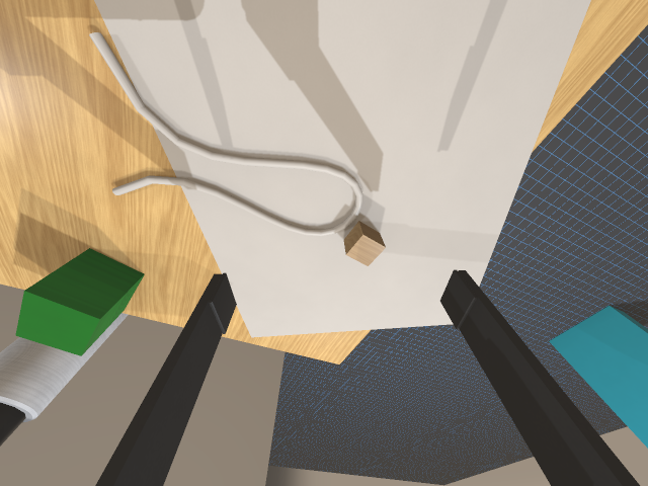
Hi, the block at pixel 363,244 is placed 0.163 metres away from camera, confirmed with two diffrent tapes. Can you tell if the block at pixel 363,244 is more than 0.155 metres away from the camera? yes
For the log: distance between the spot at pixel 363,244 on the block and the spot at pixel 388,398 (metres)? 2.808
